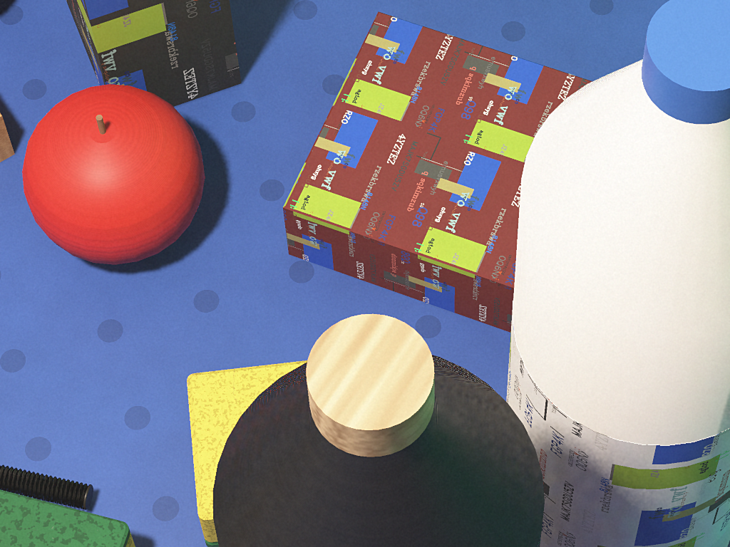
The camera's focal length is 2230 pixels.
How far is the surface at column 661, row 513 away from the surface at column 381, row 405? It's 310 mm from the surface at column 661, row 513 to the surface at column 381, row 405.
310 mm

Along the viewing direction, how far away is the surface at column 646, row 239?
777 mm

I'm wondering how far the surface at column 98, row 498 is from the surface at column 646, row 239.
415 mm

